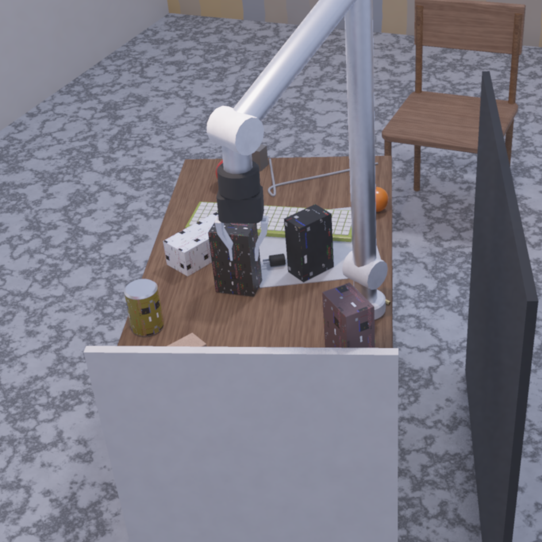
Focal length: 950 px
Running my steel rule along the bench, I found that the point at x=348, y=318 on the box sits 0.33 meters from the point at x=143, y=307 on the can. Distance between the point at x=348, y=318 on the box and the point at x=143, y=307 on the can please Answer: 0.33 meters
